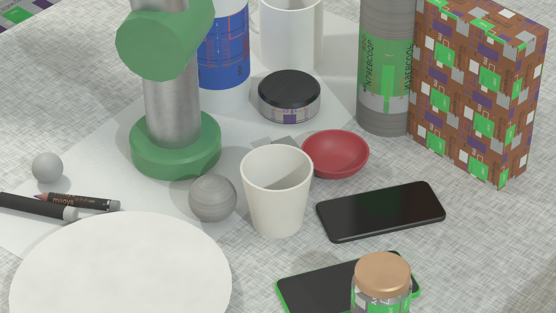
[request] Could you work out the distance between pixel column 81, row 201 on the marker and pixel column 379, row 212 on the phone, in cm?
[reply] 37 cm
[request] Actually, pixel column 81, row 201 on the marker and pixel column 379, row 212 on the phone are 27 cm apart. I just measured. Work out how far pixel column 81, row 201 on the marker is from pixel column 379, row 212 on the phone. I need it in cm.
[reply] 27 cm
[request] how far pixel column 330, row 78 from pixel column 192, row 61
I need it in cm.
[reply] 22 cm
